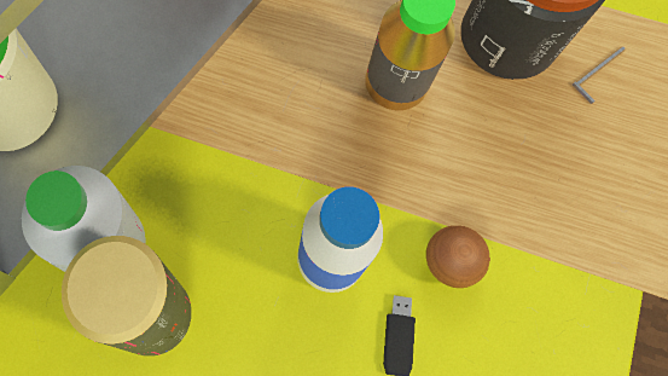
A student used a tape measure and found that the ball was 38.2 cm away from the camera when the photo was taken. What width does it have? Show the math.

Depth ≈ 38.2 cm (your figure)
Edges: (435, 233), (480, 279)
Apparent span = √((480 - 435)² + (279 - 233)²) = 64 px
Focal length ≈ 740 px
Physical span = depth · apparent span / focal length = 38.2 · 64 / 740 = 3.3 cm
